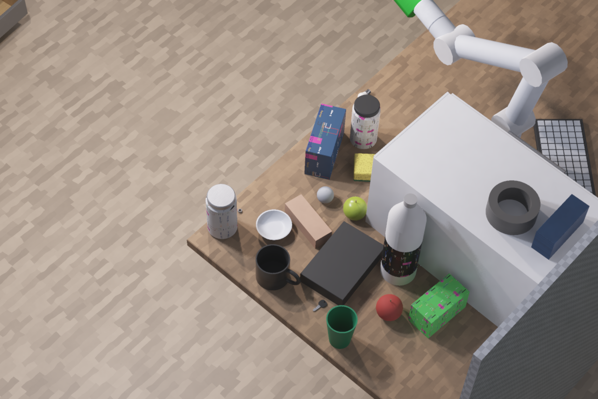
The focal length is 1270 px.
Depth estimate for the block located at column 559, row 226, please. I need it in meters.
~2.8m.
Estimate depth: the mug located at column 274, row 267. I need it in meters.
~3.1m.
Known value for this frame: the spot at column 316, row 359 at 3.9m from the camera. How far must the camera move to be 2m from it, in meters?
1.9m.
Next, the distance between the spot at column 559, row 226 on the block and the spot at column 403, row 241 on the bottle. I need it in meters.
~0.4m.
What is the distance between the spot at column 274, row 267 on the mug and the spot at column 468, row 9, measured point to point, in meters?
~1m.
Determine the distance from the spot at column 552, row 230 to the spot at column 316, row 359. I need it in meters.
~1.3m.
